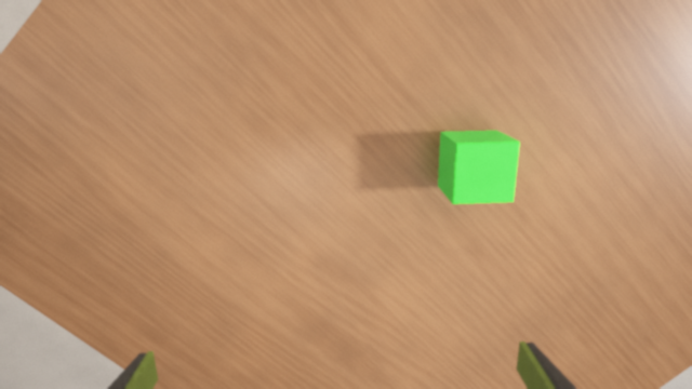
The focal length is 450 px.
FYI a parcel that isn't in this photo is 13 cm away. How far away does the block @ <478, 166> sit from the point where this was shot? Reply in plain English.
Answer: In camera coordinates, the block @ <478, 166> has a depth of 23.5 cm.
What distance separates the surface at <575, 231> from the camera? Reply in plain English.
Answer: Relative to the camera, the surface at <575, 231> sits at a depth of 28.8 cm.
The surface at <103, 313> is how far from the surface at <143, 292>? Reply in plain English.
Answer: The vector from the surface at <143, 292> to the surface at <103, 313> has a length of 3.1 cm.
